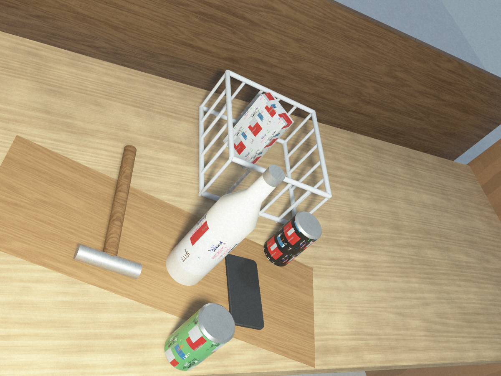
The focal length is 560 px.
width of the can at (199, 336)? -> Approx. 6.3 centimeters
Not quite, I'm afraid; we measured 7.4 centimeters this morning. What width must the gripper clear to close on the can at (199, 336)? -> 7.4 centimeters
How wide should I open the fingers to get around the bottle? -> Approx. 8.6 centimeters
